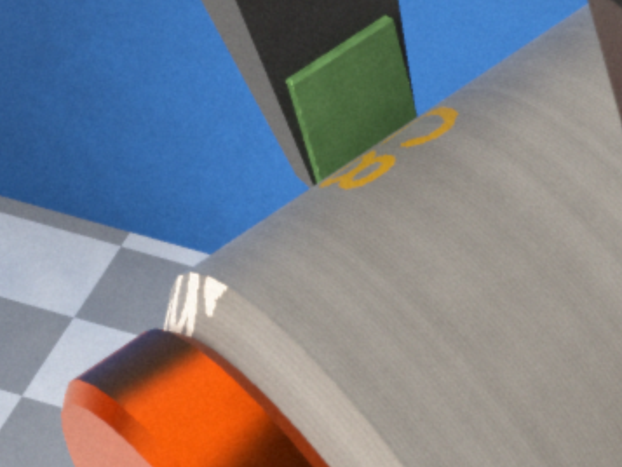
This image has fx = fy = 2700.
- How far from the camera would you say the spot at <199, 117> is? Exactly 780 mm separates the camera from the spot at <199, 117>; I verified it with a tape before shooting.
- 780 mm
